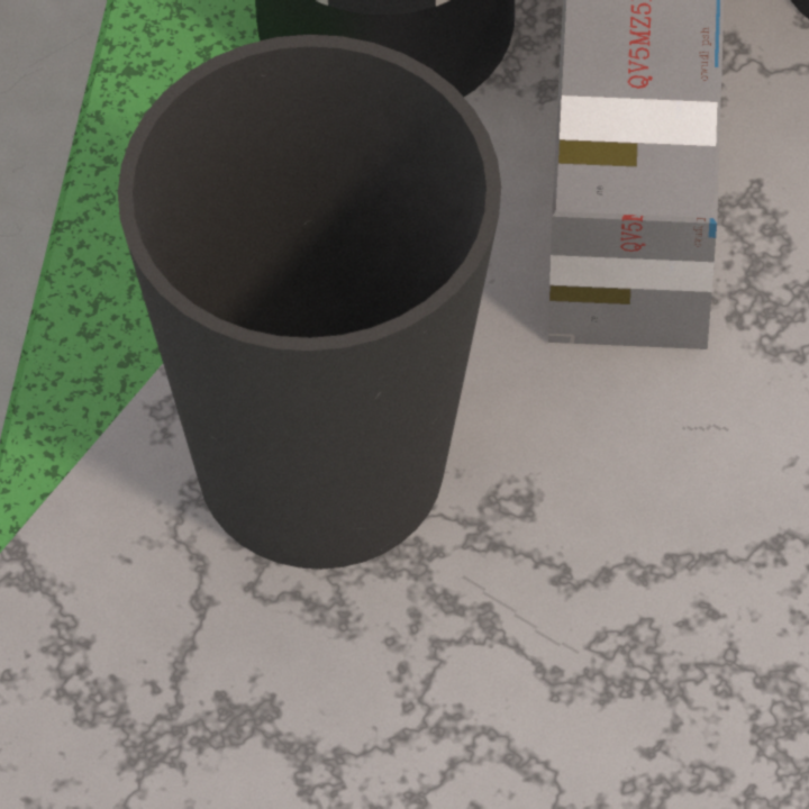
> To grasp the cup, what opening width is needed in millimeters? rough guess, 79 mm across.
72 mm
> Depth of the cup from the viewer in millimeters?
1102 mm
